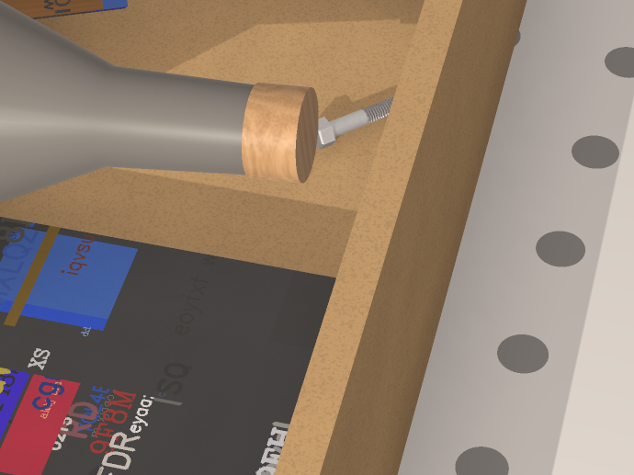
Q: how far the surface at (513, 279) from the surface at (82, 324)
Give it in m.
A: 0.147 metres
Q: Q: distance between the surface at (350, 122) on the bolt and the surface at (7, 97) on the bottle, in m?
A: 0.151 metres
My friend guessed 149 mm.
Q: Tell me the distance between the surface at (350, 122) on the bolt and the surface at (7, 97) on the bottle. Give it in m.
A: 0.151 metres
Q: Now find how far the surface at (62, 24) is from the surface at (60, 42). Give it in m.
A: 0.141 metres
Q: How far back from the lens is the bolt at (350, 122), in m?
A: 0.855 metres
